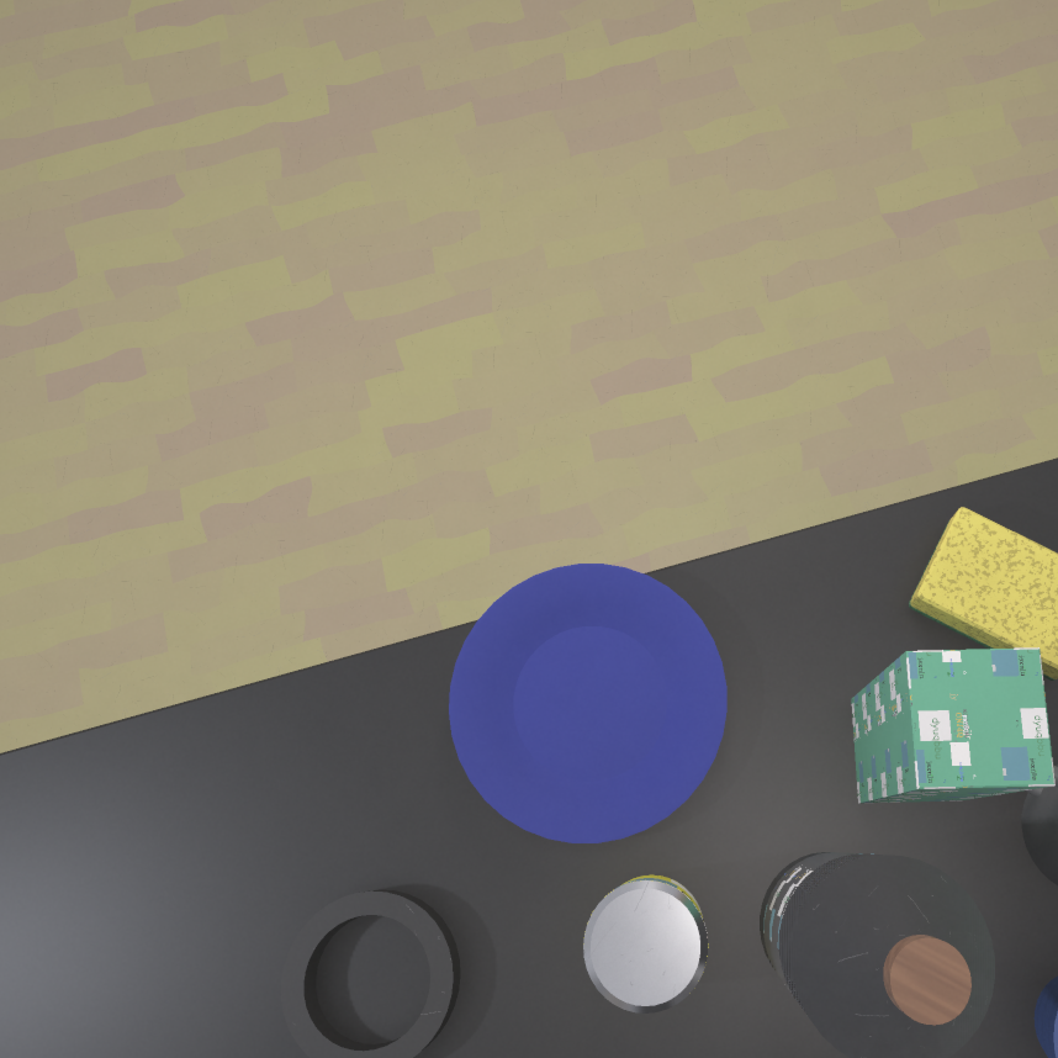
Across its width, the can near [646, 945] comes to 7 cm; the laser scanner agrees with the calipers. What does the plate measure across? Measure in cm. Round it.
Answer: 19
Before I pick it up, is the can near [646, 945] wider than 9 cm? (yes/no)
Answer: no
